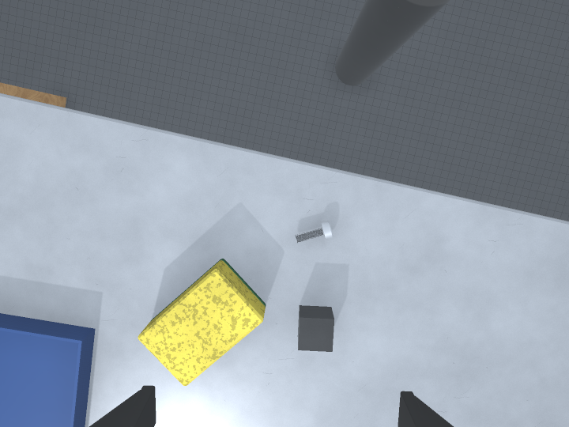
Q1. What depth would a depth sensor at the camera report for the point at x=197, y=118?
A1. Somewhere near 1.115 m.

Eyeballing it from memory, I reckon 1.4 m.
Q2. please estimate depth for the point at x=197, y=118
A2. The point at x=197, y=118 sits about 1.115 m away.

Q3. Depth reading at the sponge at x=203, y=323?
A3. Maybe 0.368 m.

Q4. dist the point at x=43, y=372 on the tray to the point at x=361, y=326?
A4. My estimate is 0.302 m.

